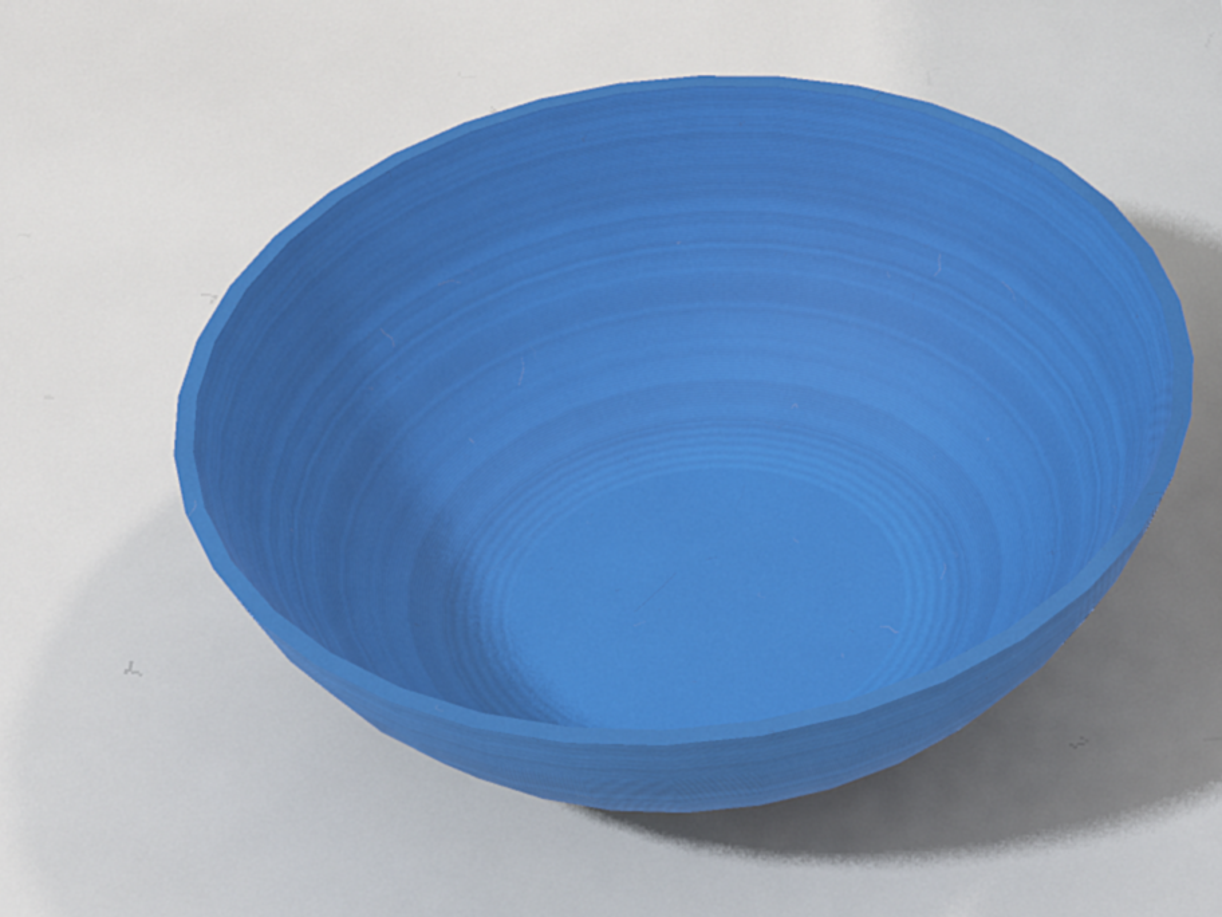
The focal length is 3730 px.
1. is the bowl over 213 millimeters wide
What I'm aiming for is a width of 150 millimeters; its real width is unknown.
nope
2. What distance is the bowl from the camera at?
Estimated at 634 millimeters.
